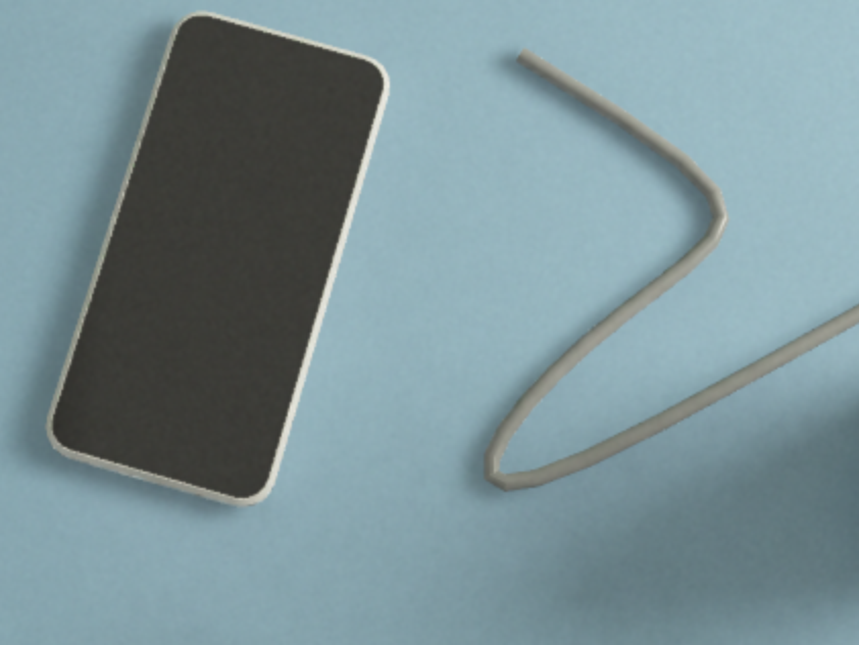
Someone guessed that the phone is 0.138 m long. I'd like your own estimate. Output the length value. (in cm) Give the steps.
Distance ≈ 79.6 cm
Edges: (151, 482), (283, 34)
Apparent size = √((283 − 151)² + (482 − 34)²) = 467 px
Focal length ≈ 2390 px
Actual size = distance × apparent size ÷ focal length = 79.6 × 467 ÷ 2390 = 15.6 cm
